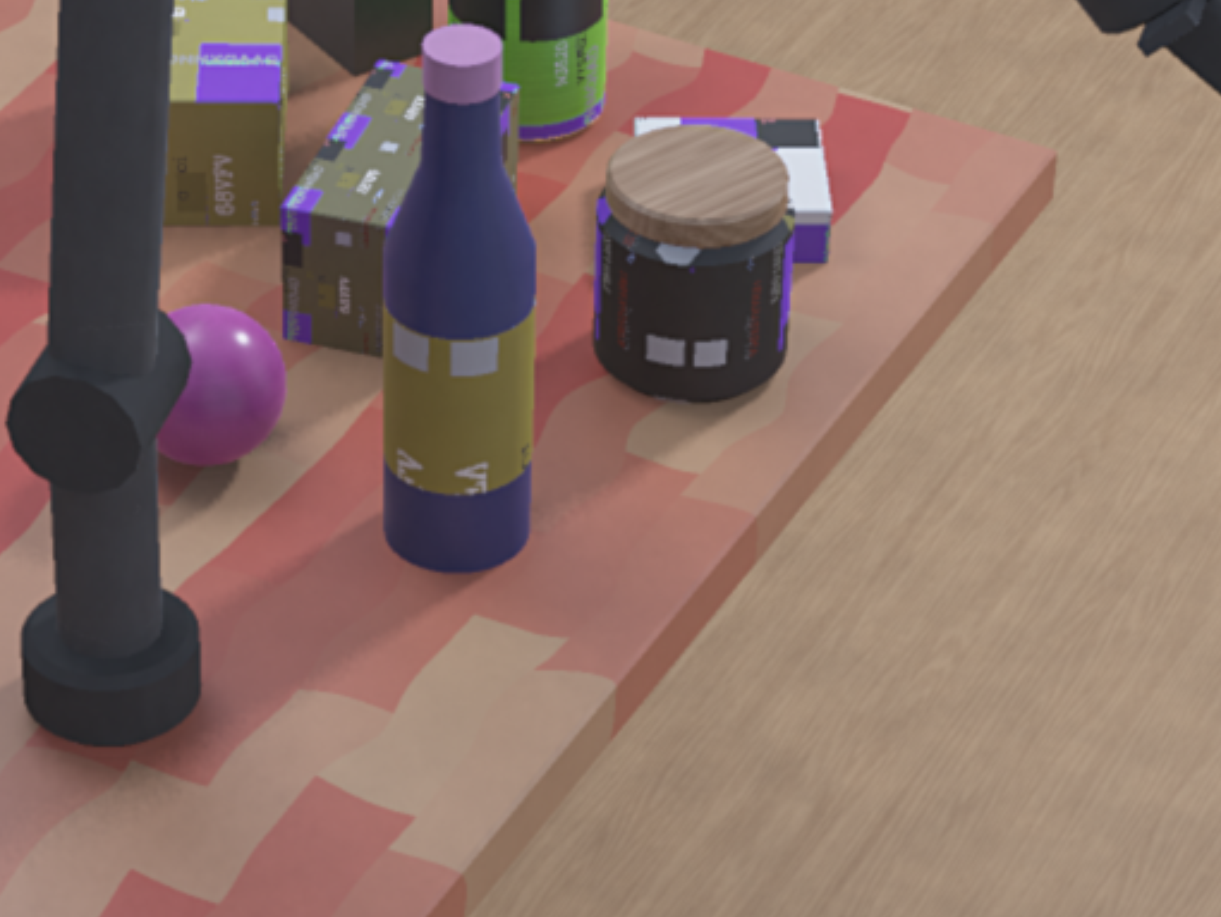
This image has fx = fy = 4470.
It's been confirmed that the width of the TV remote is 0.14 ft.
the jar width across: 0.3 ft
